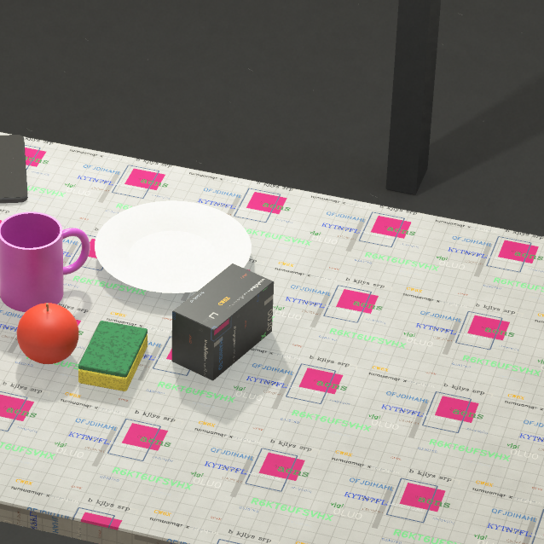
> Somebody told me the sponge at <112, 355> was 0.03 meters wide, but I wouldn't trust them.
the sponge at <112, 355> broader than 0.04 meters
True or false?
true
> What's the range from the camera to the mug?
~3.33 meters
